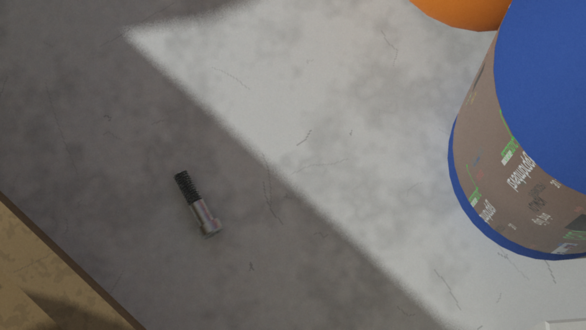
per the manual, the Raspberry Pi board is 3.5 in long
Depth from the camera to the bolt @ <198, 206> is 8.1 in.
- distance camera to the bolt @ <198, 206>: 8.1 in
